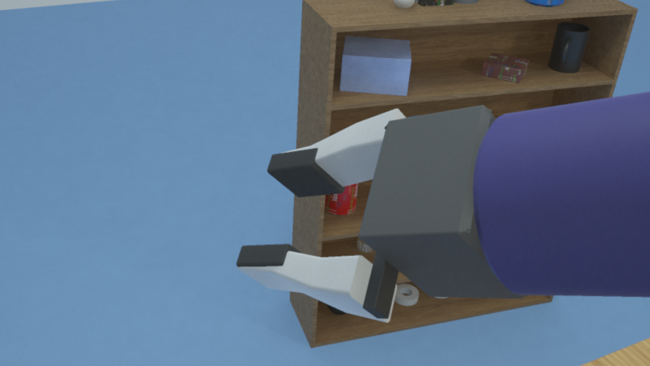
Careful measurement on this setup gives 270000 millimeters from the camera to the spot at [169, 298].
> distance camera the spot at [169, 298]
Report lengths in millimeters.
Roughly 1780 millimeters. The 270000 millimeters figure must have the wrong number or unit.
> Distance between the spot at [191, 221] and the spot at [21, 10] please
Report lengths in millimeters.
2244 millimeters
